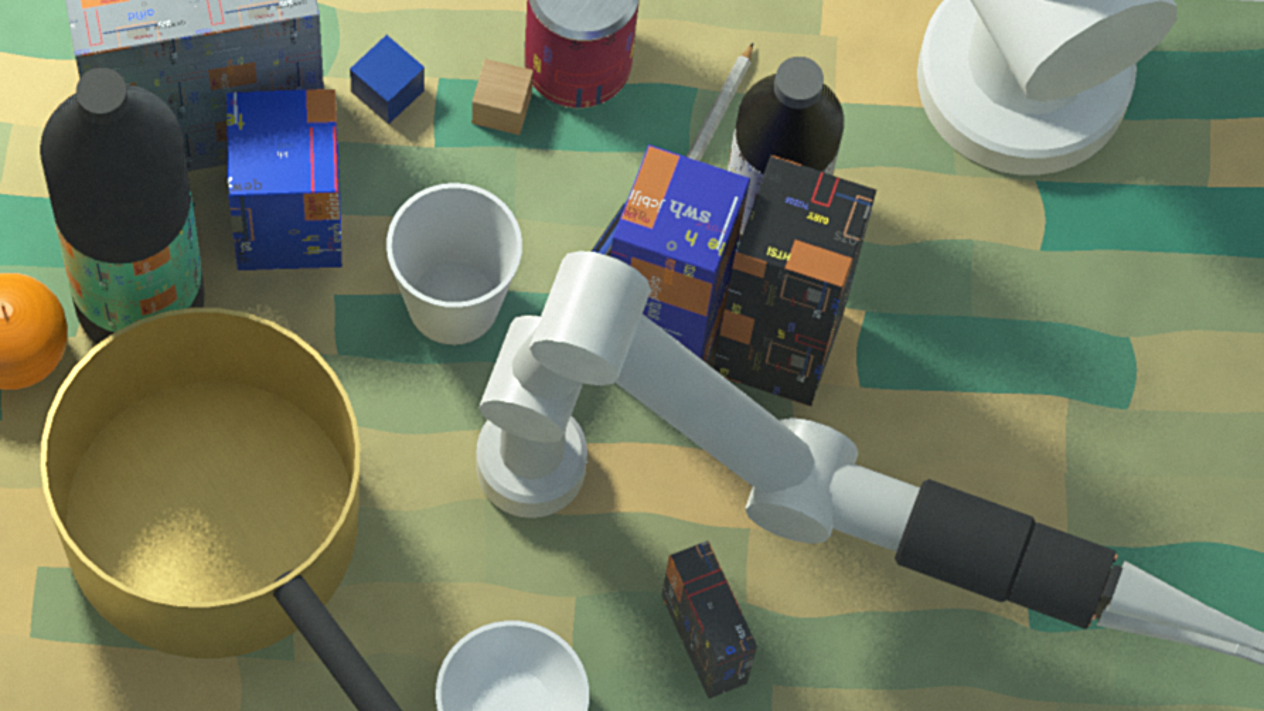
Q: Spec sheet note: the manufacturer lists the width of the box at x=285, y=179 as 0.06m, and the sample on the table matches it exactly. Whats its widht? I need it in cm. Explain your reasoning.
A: Actual size = 6.0 cm (given)
There's nothing to calculate: the width is 6.0 cm.
